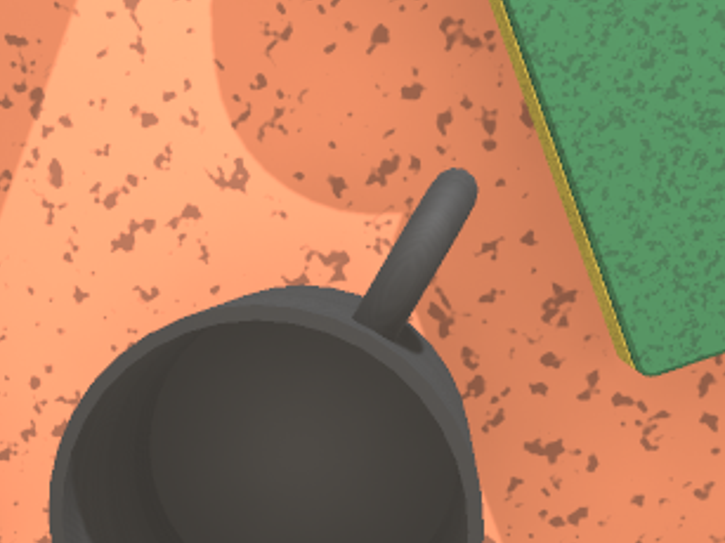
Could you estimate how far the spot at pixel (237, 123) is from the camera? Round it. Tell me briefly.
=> Depth: 30 cm.
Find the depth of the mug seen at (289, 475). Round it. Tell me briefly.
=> Looks like 30 cm.
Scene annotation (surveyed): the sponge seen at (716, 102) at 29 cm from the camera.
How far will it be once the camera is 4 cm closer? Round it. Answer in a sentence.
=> Going by the figure you gave, it's 25 cm.
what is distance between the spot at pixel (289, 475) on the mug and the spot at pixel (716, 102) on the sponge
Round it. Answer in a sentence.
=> It comes to 15 cm.
